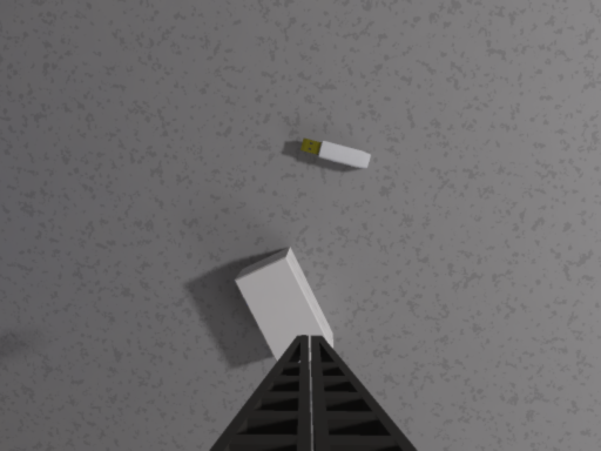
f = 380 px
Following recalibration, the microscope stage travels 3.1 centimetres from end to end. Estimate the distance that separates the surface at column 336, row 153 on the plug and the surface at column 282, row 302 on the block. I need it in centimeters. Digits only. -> 10
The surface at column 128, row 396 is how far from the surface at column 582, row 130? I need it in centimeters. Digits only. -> 36.5
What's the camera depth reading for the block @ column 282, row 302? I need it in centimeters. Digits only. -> 24.1
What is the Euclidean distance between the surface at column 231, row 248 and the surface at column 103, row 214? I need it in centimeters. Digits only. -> 9.3
